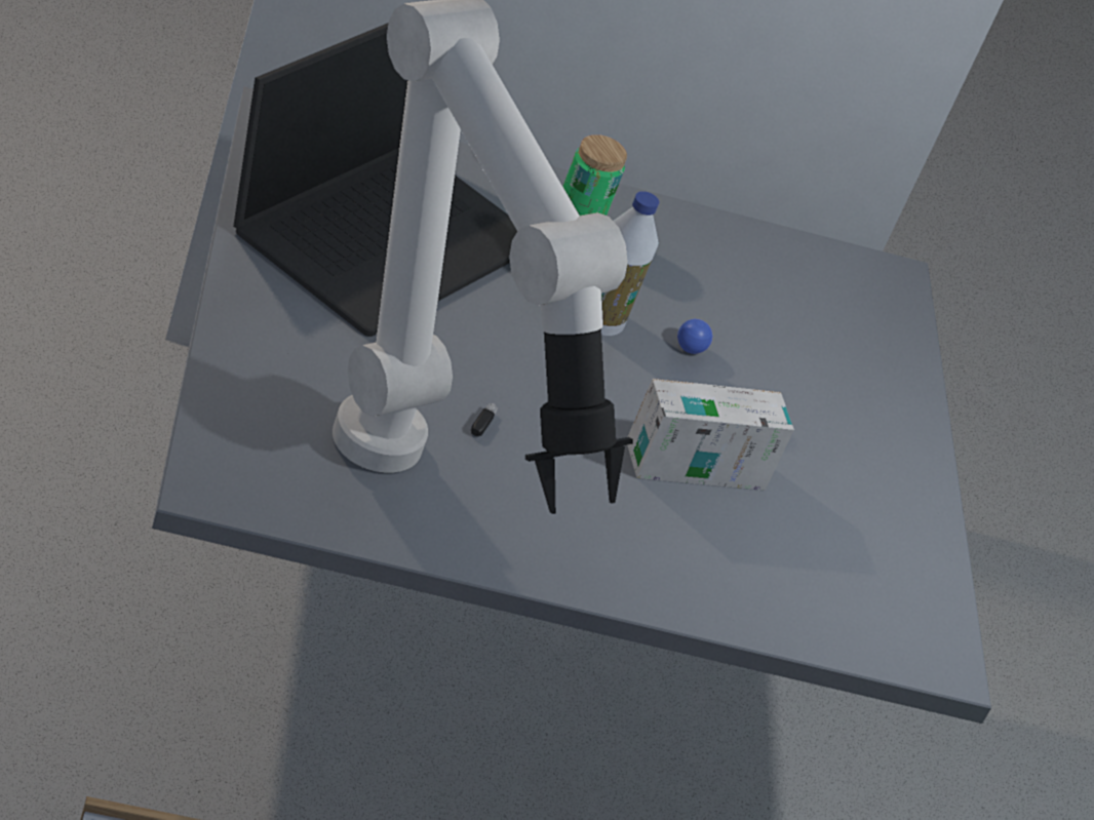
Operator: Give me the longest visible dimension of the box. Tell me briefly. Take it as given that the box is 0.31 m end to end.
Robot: I'll go with the given 0.31 m.
